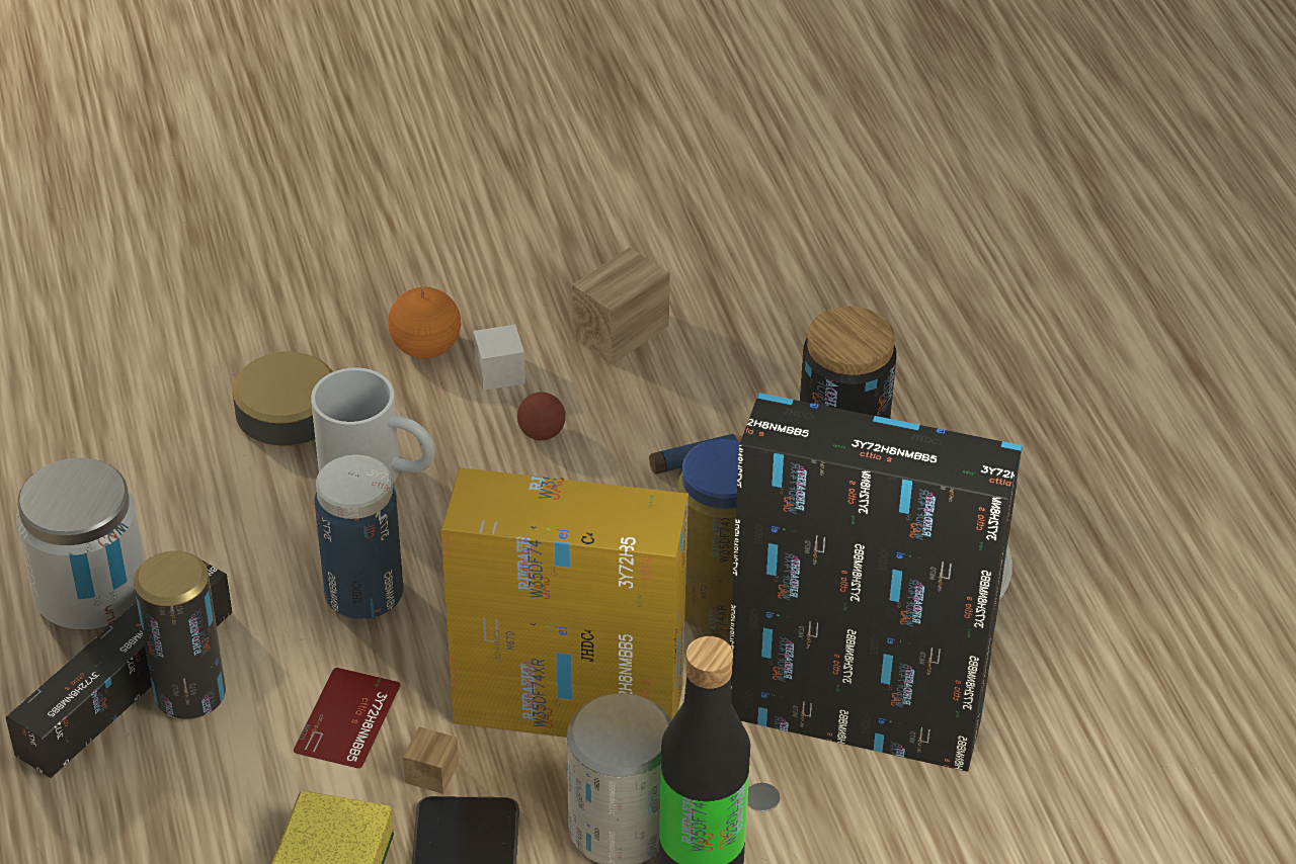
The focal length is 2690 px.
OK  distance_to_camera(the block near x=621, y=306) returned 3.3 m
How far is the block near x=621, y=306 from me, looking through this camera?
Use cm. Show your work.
Depth = 330.0 cm (your figure)
No estimate is needed, so the answer is 330.0 cm.
